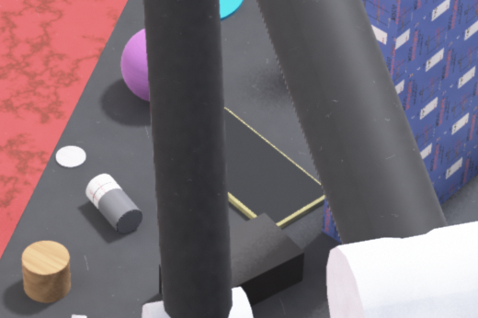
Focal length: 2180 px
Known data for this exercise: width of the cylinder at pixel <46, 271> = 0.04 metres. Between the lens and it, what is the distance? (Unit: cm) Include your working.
Actual size = 4.0 cm (your figure)
Endpoints: (23, 272), (69, 270)
Size in the image = √((69 - 23)² + (272 - 270)²) = 46 px
Depth = focal length × actual size / size in the image = 2180 × 4.0 / 46 = 189.6 cm
